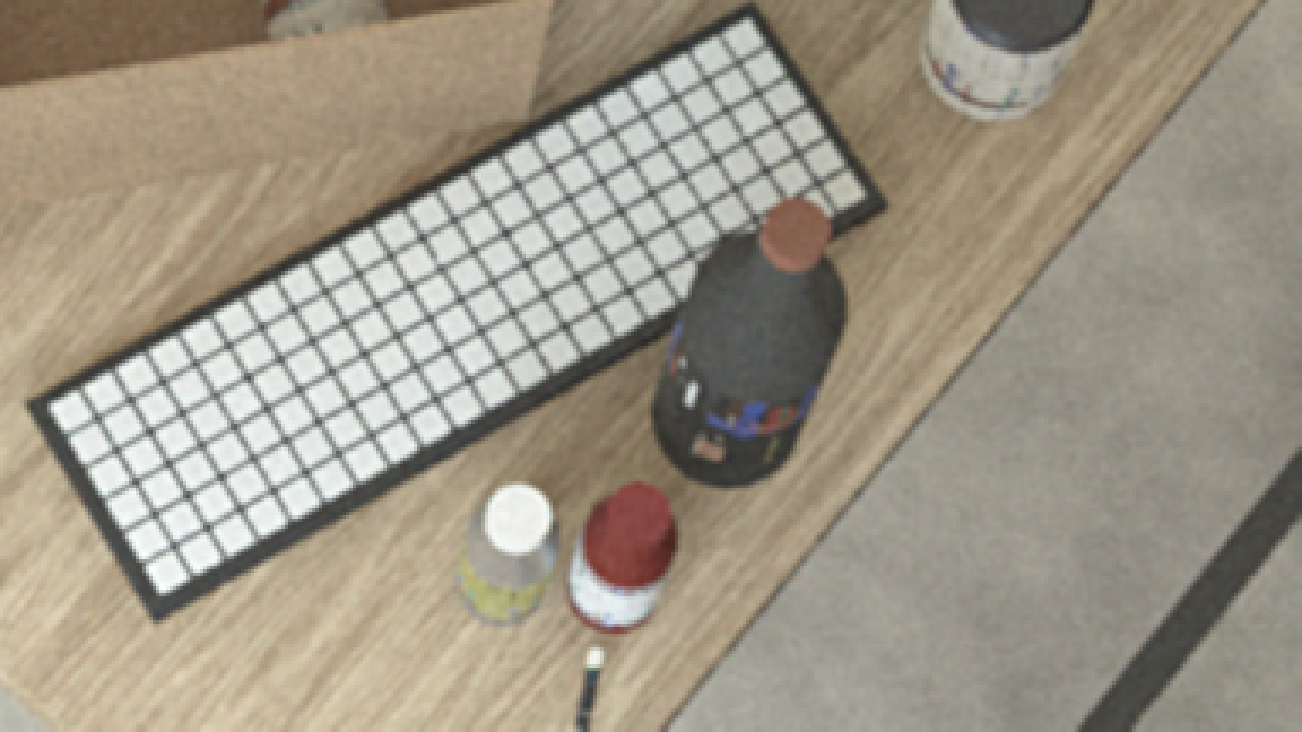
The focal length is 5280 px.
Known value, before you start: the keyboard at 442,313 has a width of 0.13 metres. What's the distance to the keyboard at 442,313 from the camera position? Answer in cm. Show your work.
Real size ≈ 13.0 cm (from the question)
Edges: (394, 196), (519, 418)
Apparent size = √((519 − 394)² + (418 − 196)²) = 255 px
Distance from the camera = focal length × real size ÷ apparent size = 5280 × 13.0 ÷ 255 = 269.2 cm
